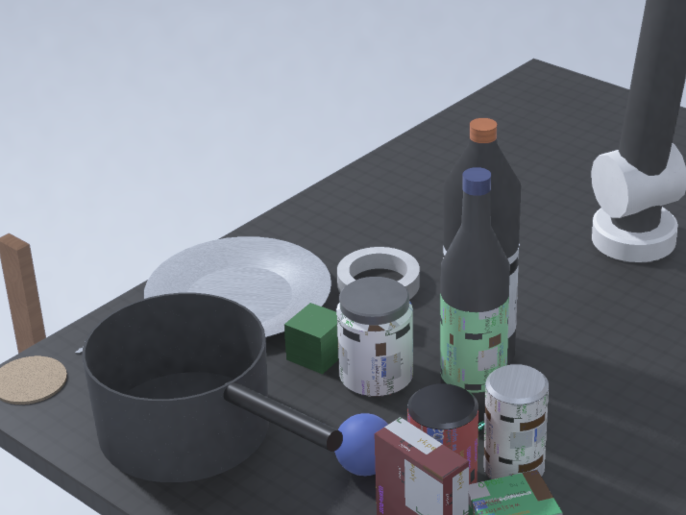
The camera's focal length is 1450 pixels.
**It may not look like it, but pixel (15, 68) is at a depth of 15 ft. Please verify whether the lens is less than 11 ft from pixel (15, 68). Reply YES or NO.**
NO

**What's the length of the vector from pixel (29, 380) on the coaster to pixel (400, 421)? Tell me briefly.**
2 ft

